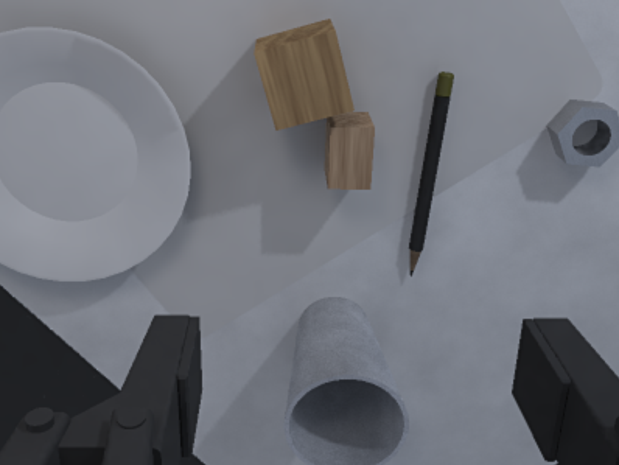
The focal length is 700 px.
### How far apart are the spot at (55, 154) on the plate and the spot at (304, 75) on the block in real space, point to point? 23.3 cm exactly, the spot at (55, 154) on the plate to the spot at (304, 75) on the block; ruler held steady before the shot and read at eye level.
23.3 cm

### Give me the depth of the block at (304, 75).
roughly 51.1 cm

